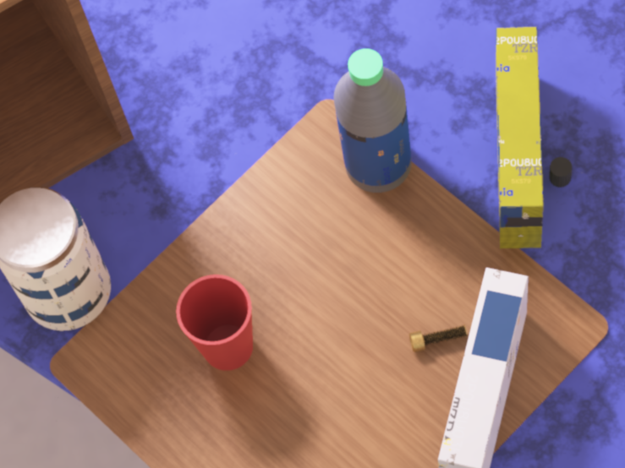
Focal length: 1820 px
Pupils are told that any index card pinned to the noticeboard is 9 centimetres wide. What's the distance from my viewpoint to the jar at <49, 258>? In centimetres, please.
159 centimetres.
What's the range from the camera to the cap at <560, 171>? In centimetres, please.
172 centimetres.
